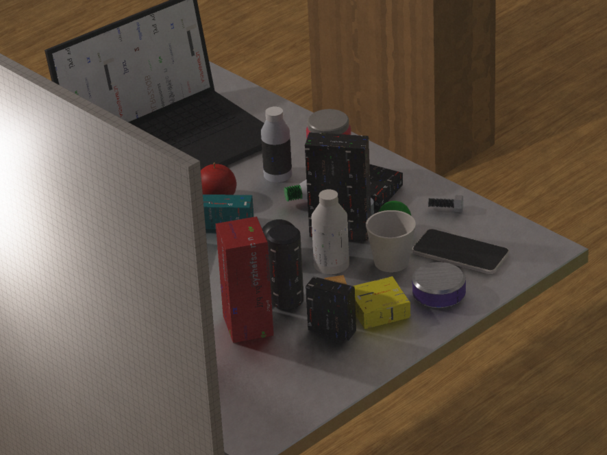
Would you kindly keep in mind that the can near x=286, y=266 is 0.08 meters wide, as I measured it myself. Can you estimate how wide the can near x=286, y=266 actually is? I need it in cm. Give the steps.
Physical span = 8.0 cm (your figure)
There's nothing to calculate: the width is 8.0 cm.
